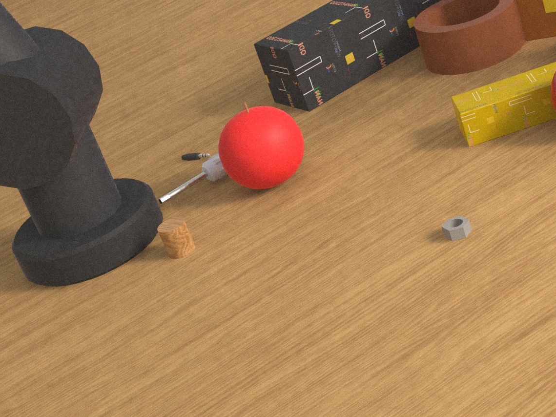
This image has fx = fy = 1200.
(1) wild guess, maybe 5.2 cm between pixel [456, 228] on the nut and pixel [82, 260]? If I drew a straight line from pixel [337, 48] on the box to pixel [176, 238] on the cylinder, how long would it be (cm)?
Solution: 32.4 cm
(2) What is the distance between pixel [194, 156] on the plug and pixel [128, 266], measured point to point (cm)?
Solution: 20.1 cm
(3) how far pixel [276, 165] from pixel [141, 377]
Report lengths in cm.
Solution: 26.8 cm
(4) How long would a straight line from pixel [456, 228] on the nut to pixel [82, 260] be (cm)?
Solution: 34.9 cm
